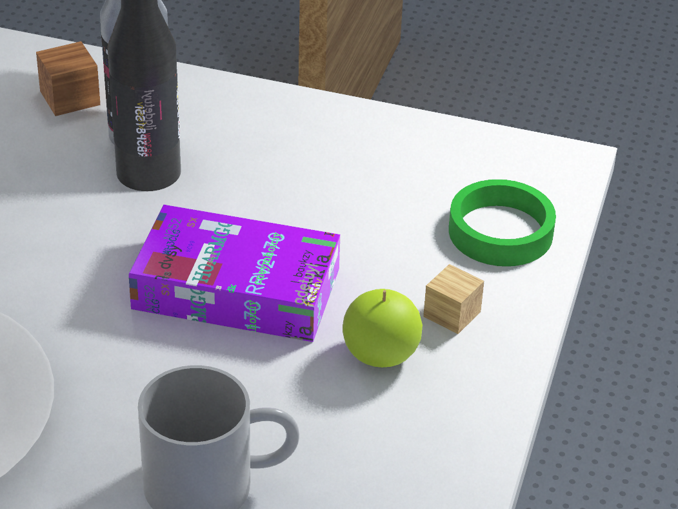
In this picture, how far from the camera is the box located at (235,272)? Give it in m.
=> 1.4 meters
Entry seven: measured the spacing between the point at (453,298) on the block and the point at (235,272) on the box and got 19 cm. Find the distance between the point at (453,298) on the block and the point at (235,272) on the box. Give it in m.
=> 0.19 meters
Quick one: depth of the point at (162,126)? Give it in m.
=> 1.57 meters
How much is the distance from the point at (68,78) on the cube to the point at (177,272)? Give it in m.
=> 0.32 meters
